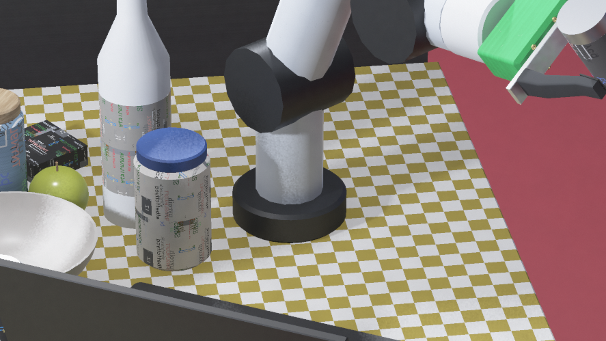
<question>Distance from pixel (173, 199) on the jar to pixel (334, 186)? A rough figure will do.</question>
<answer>That's roughly 0.2 meters.</answer>
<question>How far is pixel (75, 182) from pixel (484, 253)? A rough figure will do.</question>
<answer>I get 0.4 meters.</answer>
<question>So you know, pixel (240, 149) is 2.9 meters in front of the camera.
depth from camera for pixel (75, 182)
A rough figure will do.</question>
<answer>2.7 meters from the camera.</answer>
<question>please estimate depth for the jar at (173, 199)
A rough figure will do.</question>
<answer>It's 2.6 meters away.</answer>
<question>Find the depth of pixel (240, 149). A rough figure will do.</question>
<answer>Depth: 2.9 meters.</answer>
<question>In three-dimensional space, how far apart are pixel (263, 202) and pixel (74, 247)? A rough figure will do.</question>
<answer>0.2 meters</answer>
